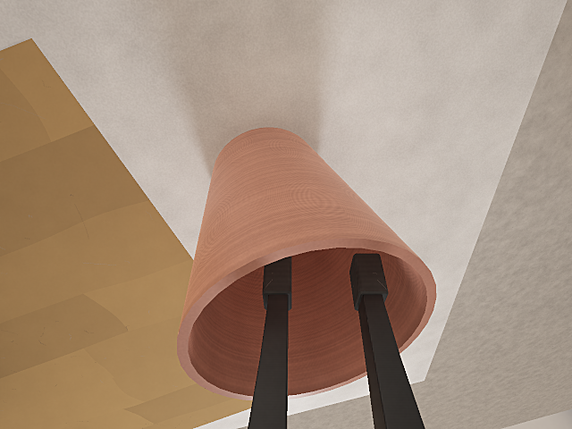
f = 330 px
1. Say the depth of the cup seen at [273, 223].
8.6 centimeters
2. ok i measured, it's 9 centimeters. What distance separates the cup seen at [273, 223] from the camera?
9 centimeters
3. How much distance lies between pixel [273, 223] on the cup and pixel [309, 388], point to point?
7.9 centimeters
